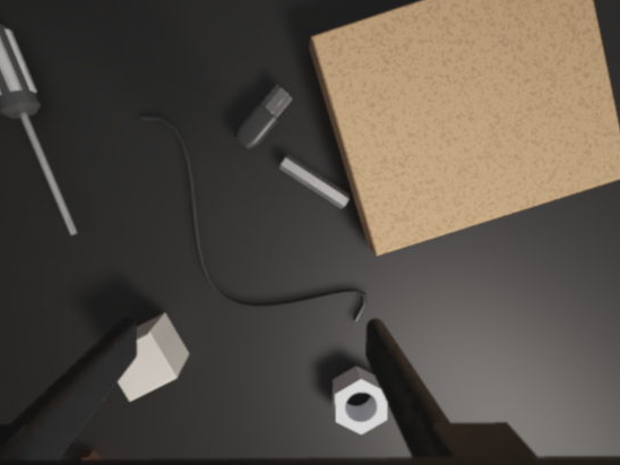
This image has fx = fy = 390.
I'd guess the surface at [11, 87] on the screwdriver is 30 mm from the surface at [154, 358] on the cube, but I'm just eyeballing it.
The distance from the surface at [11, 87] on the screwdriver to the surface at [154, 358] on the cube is 169 mm.
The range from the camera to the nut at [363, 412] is 264 mm.
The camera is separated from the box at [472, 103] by 222 mm.
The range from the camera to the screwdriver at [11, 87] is 206 mm.
